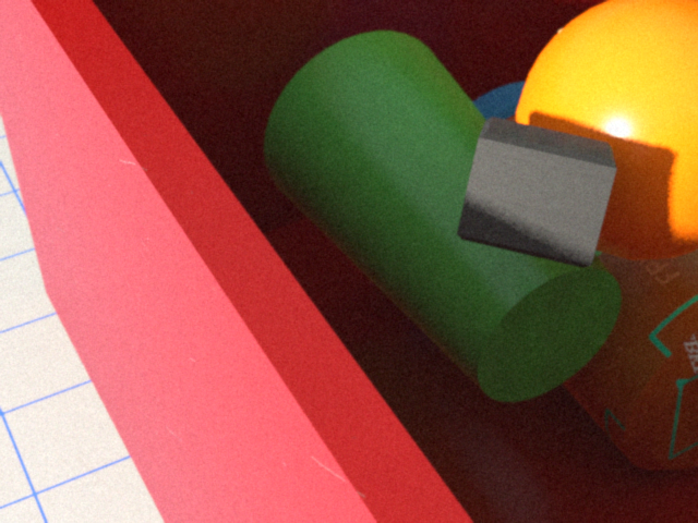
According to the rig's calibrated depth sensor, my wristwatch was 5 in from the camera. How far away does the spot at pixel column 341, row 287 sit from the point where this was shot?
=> 18 in
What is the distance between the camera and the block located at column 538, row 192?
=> 11 in
